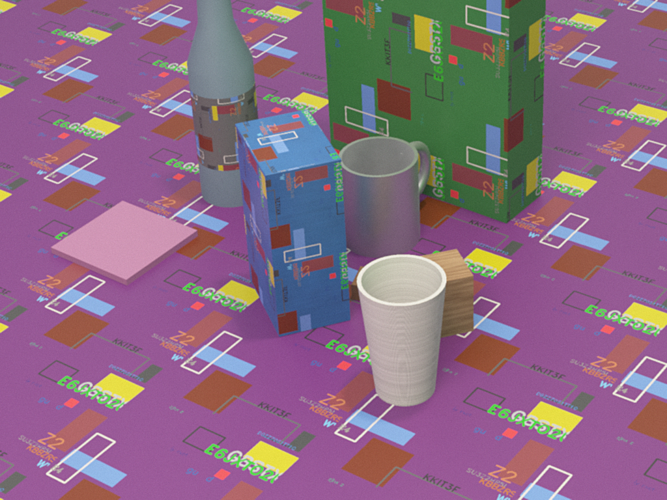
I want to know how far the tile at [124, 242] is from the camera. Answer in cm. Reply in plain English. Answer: Around 143.9 cm.
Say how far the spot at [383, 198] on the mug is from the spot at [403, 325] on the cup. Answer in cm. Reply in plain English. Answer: I get 21.6 cm.
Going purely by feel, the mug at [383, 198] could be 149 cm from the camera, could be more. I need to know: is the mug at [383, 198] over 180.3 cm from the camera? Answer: Nope.
